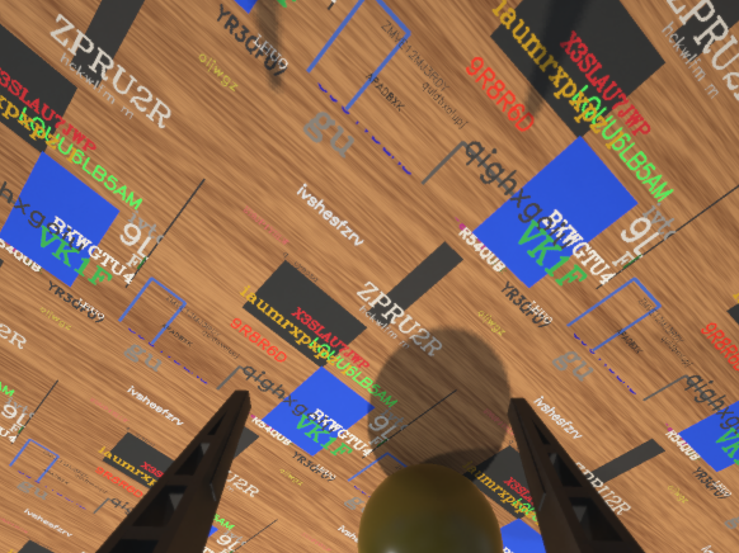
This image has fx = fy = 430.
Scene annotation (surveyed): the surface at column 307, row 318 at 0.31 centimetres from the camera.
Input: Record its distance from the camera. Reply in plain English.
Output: Roughly 20.3 centimetres. The 0.31 centimetres figure must have the wrong number or unit.
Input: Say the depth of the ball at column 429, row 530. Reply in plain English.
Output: It's about 18.2 centimetres away.
